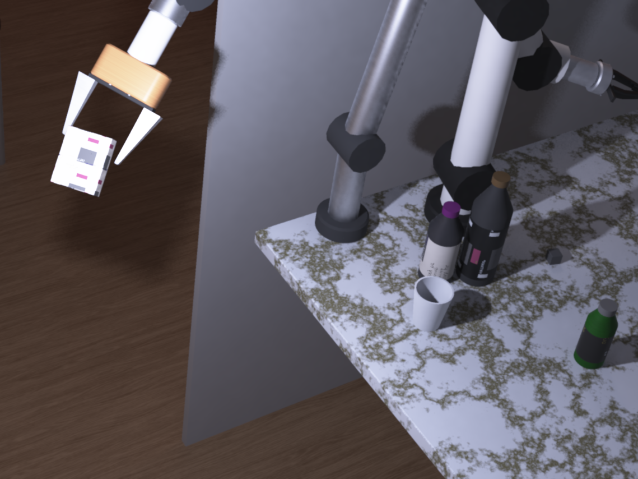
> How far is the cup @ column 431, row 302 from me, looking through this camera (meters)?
about 2.2 meters
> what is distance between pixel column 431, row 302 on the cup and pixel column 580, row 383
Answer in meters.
about 0.3 meters
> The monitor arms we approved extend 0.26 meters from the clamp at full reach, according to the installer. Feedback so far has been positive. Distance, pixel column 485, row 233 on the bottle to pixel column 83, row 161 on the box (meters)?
about 0.7 meters
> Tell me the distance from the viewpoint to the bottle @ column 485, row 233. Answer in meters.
about 2.2 meters
